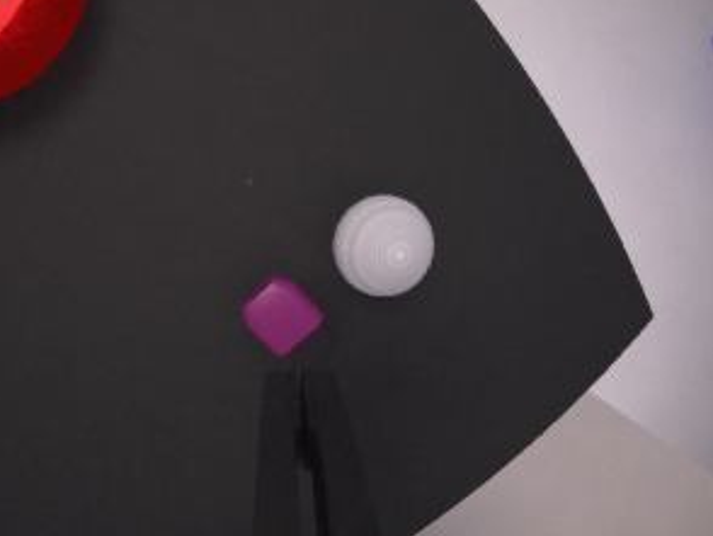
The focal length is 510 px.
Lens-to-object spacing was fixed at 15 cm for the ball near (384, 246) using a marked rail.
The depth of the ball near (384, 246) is 15 cm.
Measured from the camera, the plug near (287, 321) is 17 cm away.
